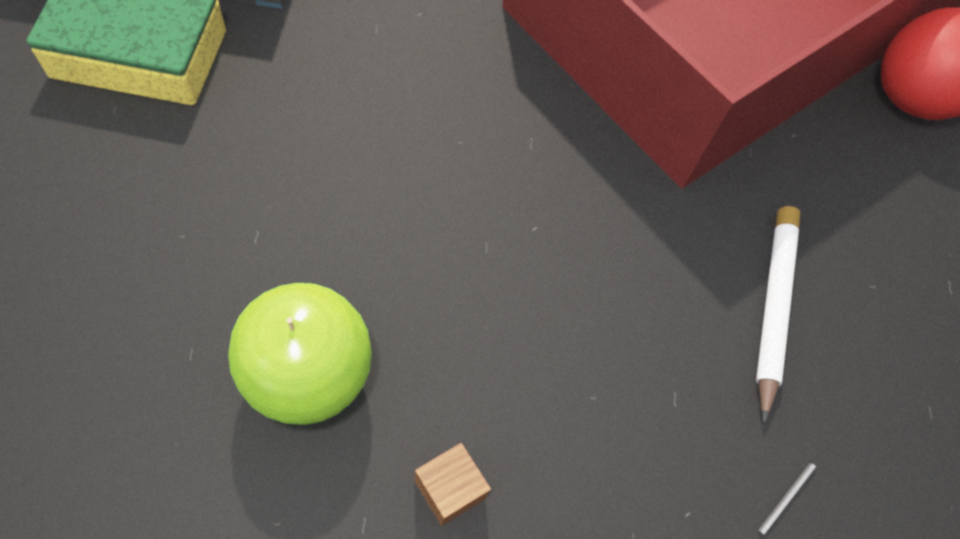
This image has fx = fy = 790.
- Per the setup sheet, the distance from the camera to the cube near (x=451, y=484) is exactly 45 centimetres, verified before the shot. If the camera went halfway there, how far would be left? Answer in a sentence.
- Going by the figure you gave, it's 22.5 centimetres.
